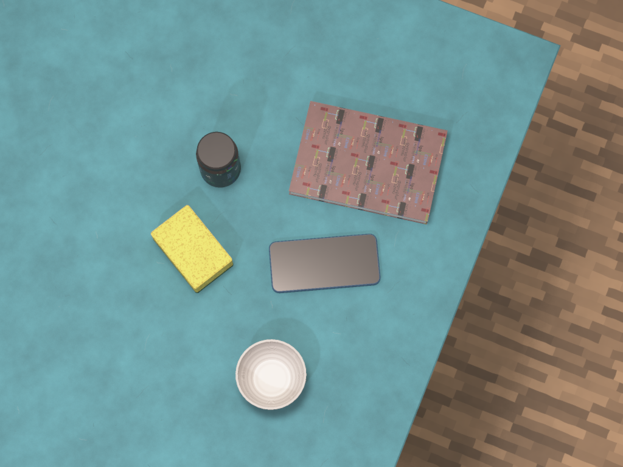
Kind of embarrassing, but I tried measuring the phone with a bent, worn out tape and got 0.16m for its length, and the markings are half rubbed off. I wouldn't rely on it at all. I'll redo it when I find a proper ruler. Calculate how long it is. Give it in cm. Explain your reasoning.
Distance ≈ 239.7 cm
Endpoints: (270, 267), (378, 258)
Span in pixels = √((378 - 270)² + (267 - 258)²) = 108 px
Focal length ≈ 1630 px
Physical span = distance × span in pixels / focal length = 239.7 × 108 / 1630 = 15.9 cm
